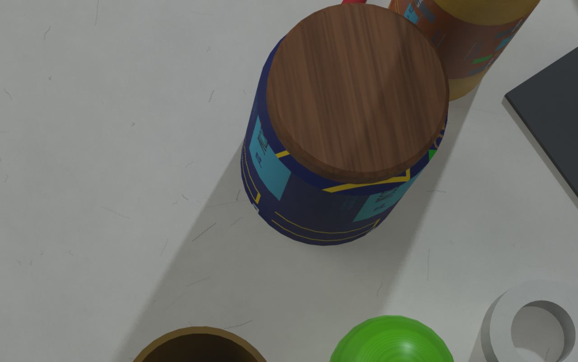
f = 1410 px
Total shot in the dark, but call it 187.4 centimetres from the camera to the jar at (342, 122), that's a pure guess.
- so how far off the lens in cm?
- 57.6 centimetres
